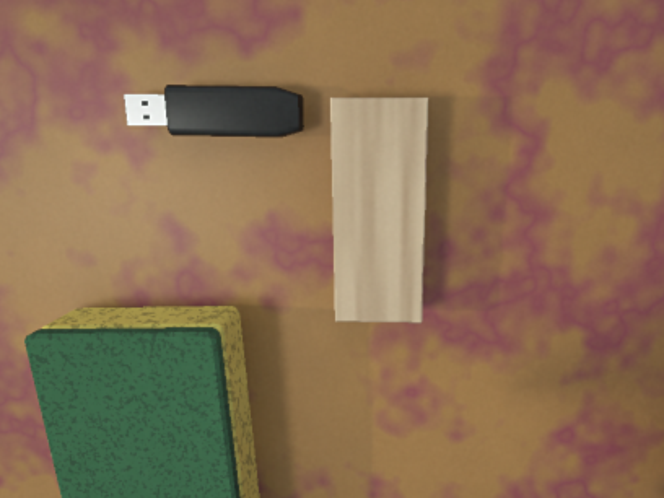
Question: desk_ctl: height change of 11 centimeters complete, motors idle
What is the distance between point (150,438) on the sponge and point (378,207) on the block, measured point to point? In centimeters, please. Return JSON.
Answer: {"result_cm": 9.6}

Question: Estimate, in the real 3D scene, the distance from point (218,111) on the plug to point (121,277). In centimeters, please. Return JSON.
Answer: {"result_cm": 6.5}

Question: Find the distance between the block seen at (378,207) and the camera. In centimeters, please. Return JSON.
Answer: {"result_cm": 15.2}

